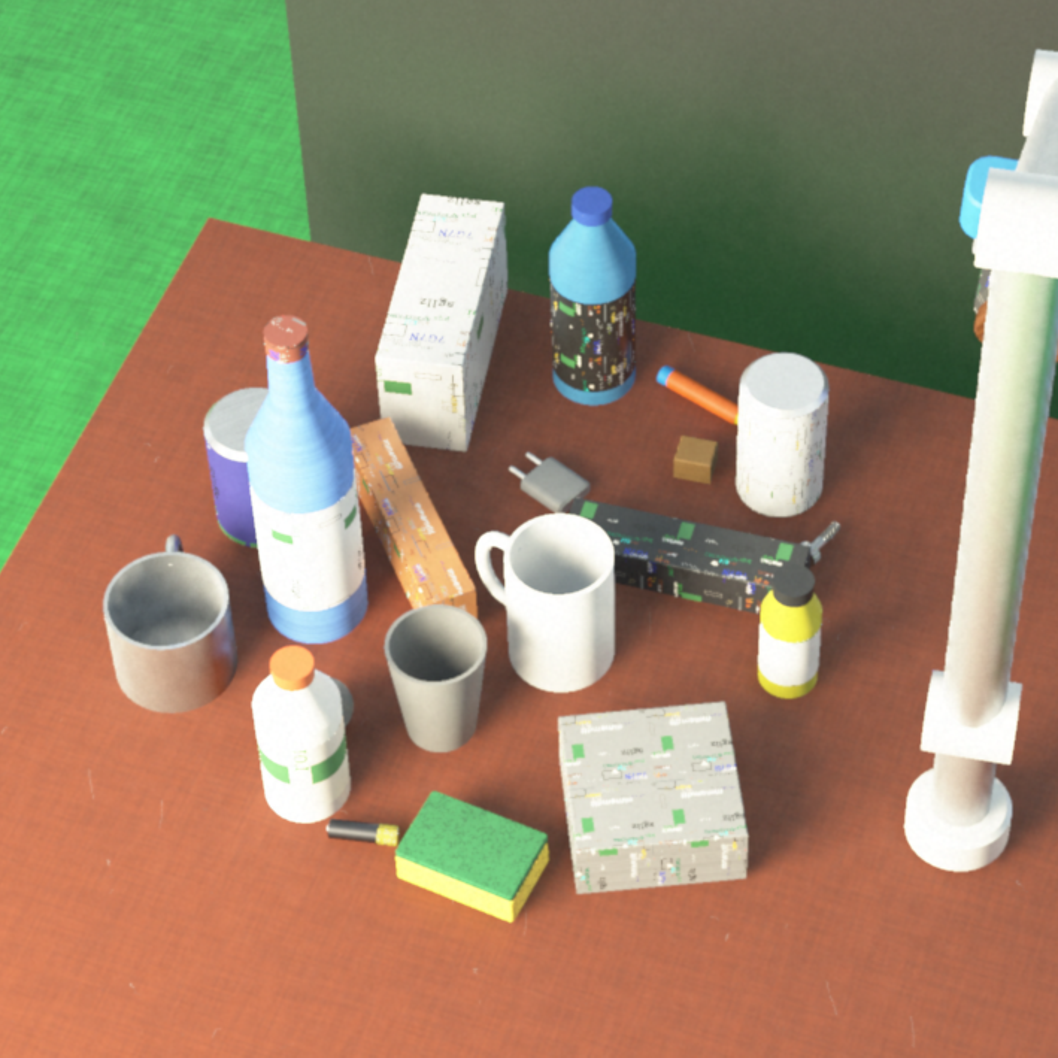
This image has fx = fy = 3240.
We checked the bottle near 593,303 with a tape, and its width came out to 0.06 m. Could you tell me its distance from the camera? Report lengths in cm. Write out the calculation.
True size = 6.0 cm (your figure)
Edges: (551, 295), (634, 295)
Size in pixels = 634 - 551 = 83 px
Depth = focal length * true size / size in pixels = 3240 * 6.0 / 83 = 234.2 cm
